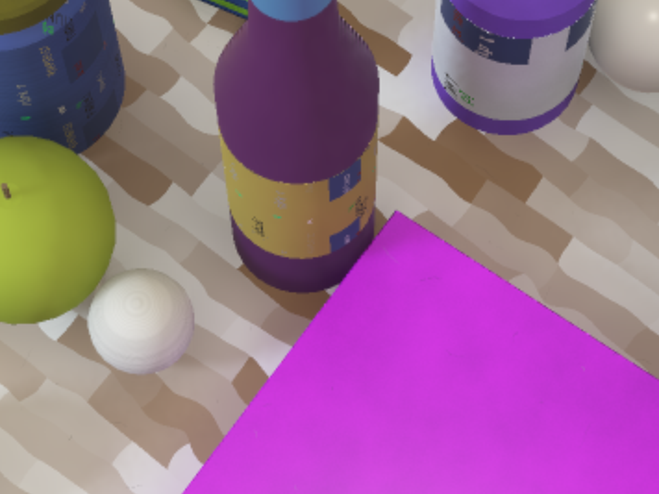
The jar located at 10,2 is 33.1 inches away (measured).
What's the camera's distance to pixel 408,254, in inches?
36.4 inches
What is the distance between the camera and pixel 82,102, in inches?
36.5 inches
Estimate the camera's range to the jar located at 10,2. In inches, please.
33.1 inches
